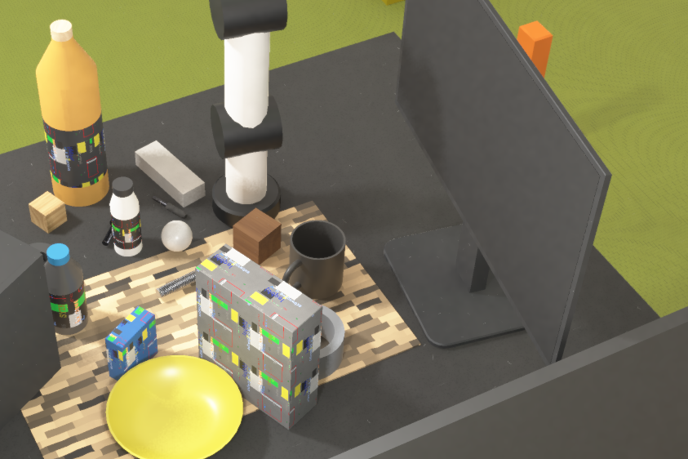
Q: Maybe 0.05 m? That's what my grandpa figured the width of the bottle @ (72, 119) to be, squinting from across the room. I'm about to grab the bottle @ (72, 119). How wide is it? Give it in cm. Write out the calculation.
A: Distance from the camera ≈ 195.6 cm
Endpoints: (42, 116), (100, 109)
Size in the image = sqrt((100 - 42)^2 + (116 - 109)^2) = 58 px
Focal length ≈ 1330 px
Real size = distance from the camera * size in the image / focal length = 195.6 * 58 / 1330 = 8.5 cm
